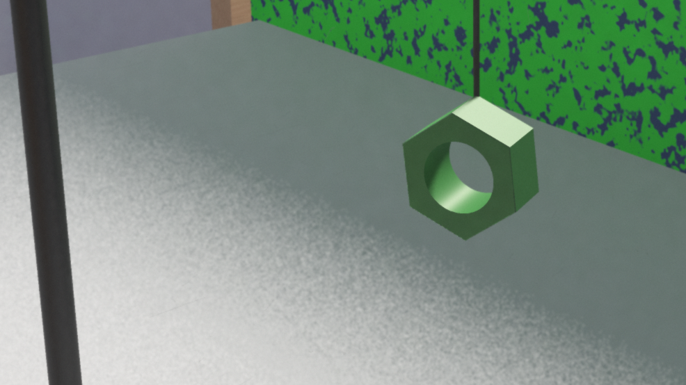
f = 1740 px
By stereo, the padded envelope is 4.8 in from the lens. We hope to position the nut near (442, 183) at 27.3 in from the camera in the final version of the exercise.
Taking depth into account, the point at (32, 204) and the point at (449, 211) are 7.3 in apart.
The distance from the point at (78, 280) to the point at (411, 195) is 16.8 in.
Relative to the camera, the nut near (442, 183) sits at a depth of 23 in.
